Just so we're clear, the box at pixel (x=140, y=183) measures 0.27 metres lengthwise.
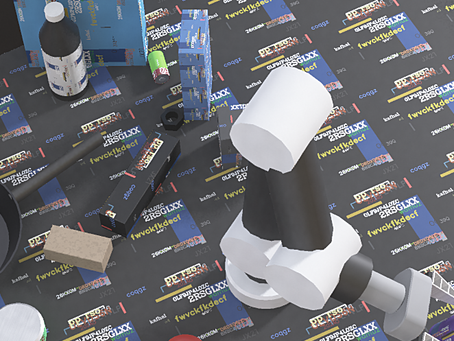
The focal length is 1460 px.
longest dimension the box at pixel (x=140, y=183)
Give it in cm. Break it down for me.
True span ~ 27.0 cm, as given
No estimate is needed, so the answer is 27.0 cm.
